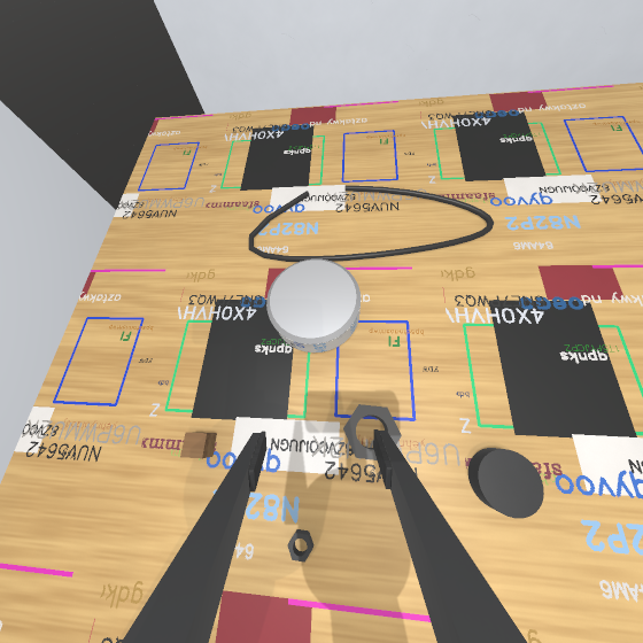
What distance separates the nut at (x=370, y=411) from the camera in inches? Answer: 8.4 inches.
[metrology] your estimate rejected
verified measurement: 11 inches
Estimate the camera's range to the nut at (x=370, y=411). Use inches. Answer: 11 inches.
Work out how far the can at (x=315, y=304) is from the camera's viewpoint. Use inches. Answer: 12.2 inches.
